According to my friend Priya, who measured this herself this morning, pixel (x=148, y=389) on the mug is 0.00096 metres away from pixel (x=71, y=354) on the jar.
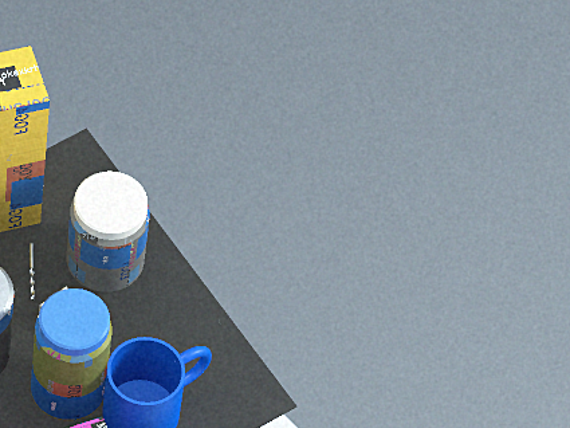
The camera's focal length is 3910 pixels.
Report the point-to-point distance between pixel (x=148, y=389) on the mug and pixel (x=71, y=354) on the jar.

About 0.14 metres, going by the photo. Is 0.00096 metres a typo?

